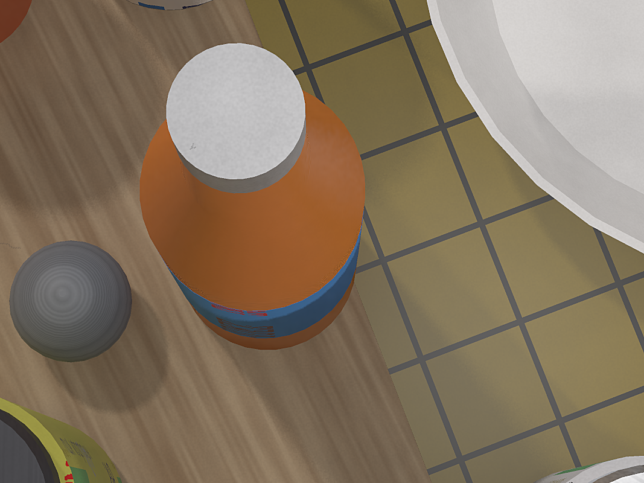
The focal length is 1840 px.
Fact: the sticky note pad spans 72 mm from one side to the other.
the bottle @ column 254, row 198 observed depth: 420 mm
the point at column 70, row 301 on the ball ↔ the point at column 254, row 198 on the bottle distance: 177 mm
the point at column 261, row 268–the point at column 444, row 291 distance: 165 mm
